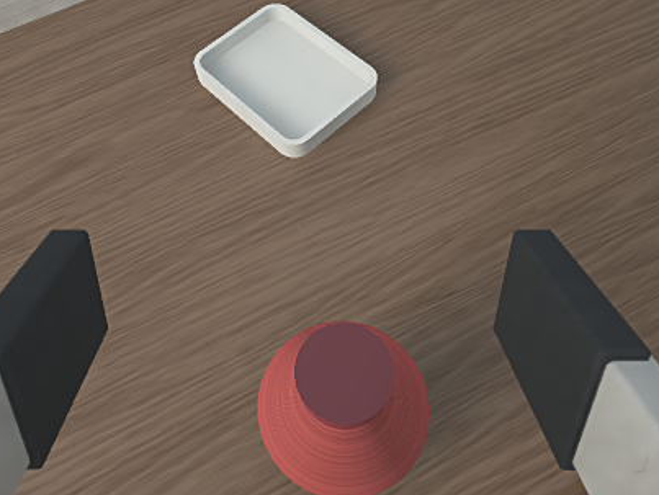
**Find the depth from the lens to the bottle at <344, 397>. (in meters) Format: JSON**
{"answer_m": 0.164}

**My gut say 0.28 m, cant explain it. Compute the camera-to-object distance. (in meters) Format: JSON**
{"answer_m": 0.164}

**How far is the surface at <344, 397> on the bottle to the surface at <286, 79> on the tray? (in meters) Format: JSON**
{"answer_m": 0.36}

